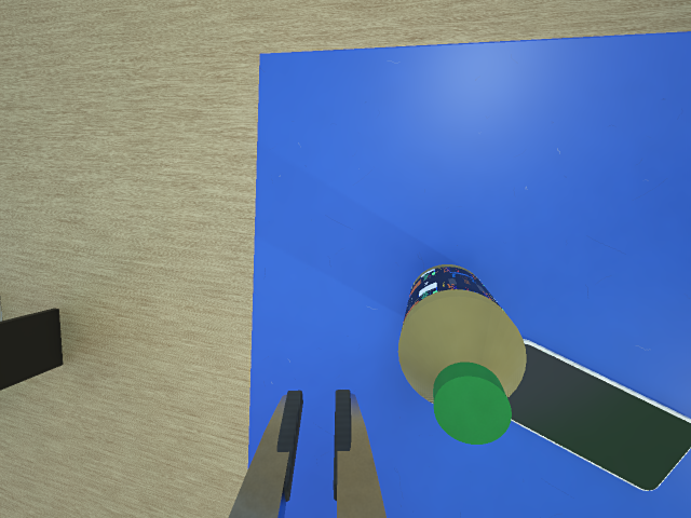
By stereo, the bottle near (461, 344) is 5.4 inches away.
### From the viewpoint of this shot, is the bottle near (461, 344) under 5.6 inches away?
Yes

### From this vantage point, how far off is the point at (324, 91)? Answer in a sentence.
That's 10.7 inches.

